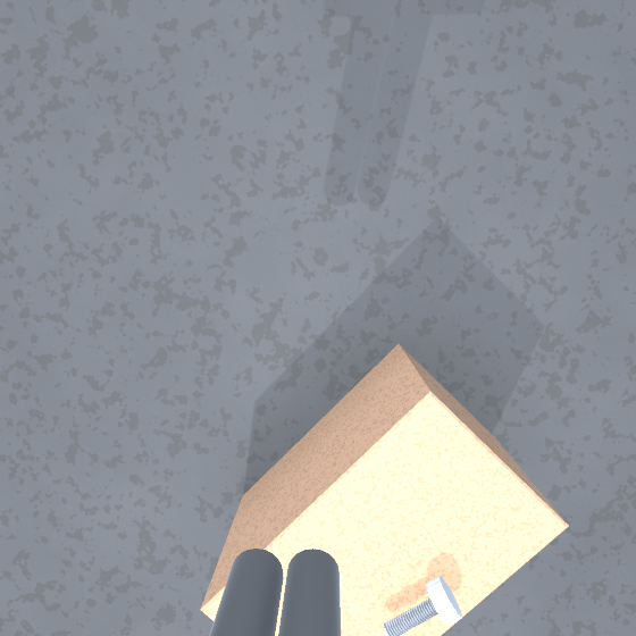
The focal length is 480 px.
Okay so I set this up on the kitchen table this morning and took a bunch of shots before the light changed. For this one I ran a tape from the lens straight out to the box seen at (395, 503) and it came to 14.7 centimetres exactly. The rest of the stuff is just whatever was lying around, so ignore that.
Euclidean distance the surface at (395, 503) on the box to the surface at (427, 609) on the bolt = 3.1 centimetres
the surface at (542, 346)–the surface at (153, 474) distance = 18.7 centimetres
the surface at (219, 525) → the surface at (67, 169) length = 17.6 centimetres
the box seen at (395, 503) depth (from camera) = 14.7 centimetres
